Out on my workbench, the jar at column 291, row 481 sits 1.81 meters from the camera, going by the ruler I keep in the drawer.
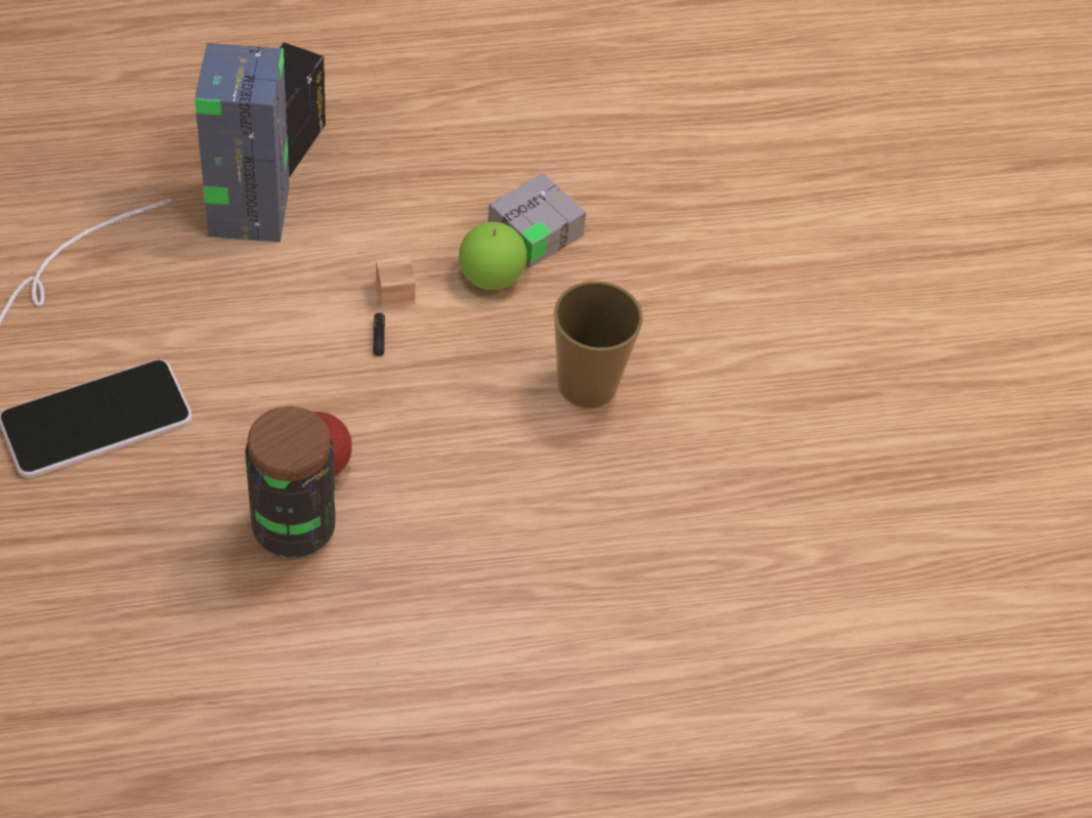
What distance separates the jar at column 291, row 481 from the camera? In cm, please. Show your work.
Depth = 181.0 cm, as given
There's nothing to calculate: the depth is 181.0 cm.
